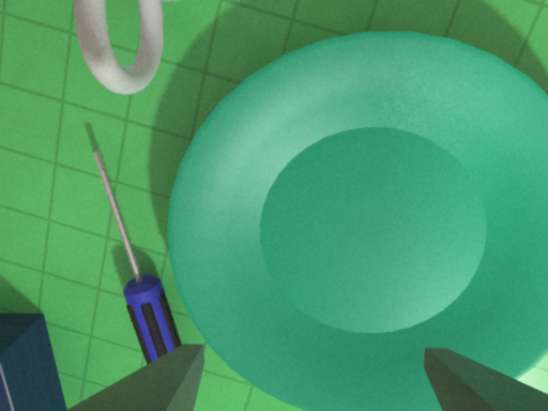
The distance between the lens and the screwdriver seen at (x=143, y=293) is 264 mm.
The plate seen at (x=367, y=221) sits 253 mm from the camera.
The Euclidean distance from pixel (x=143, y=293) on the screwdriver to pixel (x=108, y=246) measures 38 mm.
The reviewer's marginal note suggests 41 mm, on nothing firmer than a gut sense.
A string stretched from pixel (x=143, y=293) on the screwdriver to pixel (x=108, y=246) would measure 38 mm.
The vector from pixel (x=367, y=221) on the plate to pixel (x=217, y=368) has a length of 133 mm.
